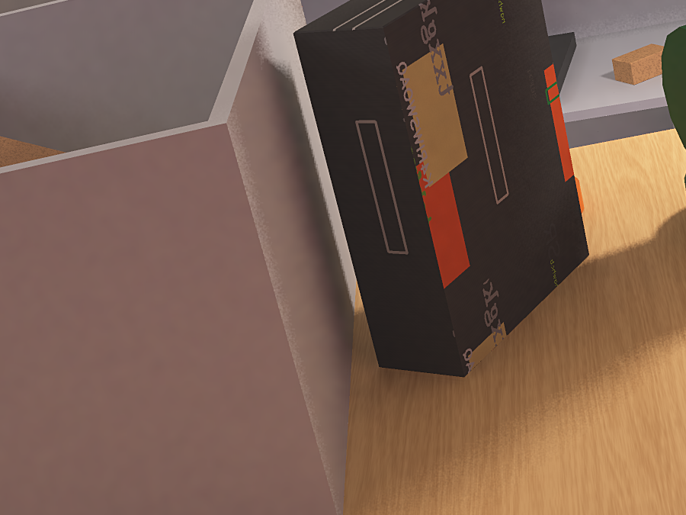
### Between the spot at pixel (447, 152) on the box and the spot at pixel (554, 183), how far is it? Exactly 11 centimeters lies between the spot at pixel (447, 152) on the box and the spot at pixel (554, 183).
11 centimeters

